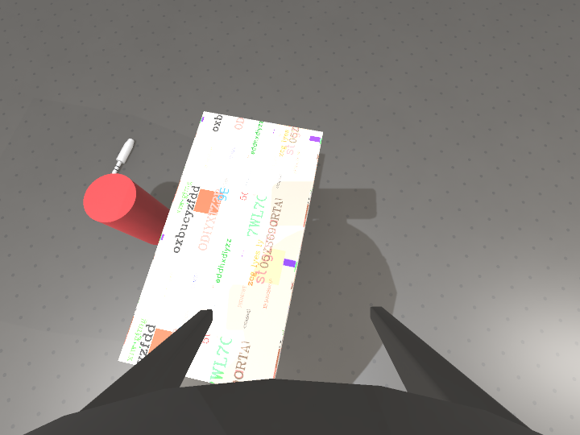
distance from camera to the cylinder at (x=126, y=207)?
18.9 cm
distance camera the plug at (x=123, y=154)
27.6 cm
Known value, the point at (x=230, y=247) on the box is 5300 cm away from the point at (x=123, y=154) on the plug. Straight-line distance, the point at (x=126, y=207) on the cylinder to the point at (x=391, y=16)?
35.3 cm
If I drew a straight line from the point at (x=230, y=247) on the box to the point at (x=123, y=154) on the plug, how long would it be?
I think there's been a mix-up: it looks like 18.6 cm, not 5300 cm.
